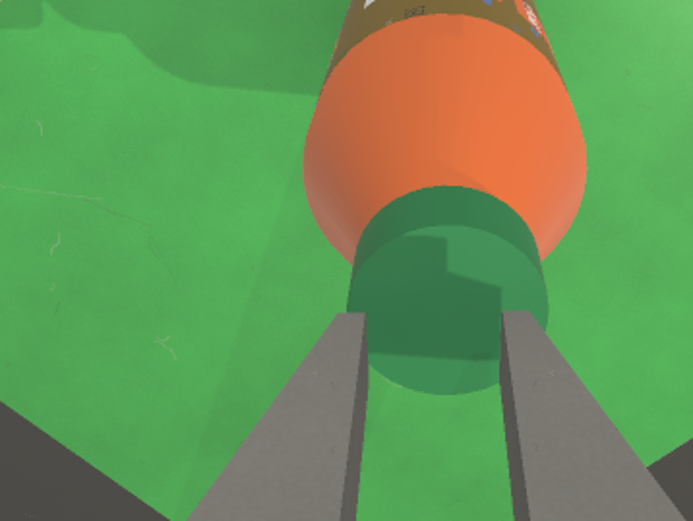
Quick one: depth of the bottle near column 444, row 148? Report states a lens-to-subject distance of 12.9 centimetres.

The z-distance from the camera to the bottle near column 444, row 148 is 12.9 centimetres.

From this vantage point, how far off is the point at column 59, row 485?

The point at column 59, row 485 sits 123.6 centimetres from the camera.

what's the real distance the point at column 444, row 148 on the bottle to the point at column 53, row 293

A string stretched from the point at column 444, row 148 on the bottle to the point at column 53, row 293 would measure 19.5 centimetres.

